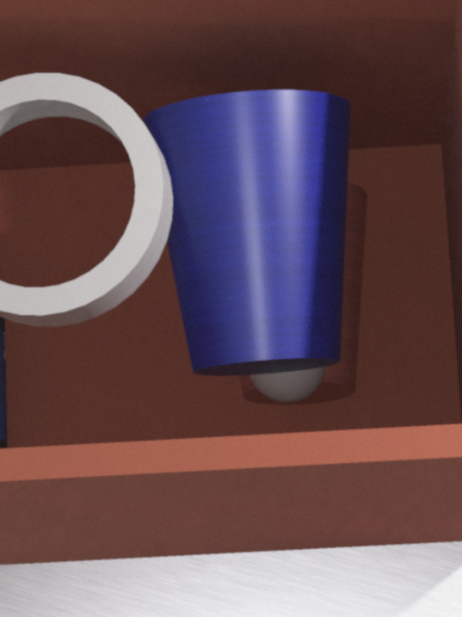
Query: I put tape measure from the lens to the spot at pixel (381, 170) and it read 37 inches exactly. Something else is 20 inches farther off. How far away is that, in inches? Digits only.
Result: 57
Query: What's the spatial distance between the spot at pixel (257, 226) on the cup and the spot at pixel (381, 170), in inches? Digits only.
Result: 6.7
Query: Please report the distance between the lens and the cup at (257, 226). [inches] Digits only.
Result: 30.7
